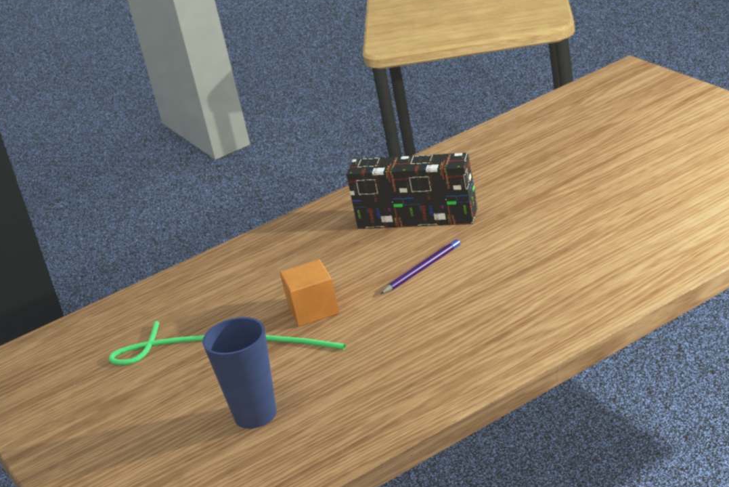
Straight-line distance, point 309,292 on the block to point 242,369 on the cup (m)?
Straight line: 0.22 metres.

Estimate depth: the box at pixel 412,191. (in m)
1.83 metres or so.

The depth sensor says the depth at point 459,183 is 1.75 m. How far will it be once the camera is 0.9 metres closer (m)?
That would be 0.85 metres.

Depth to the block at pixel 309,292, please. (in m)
It's 1.63 metres away.

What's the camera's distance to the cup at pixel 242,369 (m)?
Depth: 1.44 metres.

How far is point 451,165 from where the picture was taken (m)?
The camera is 1.75 metres from point 451,165.

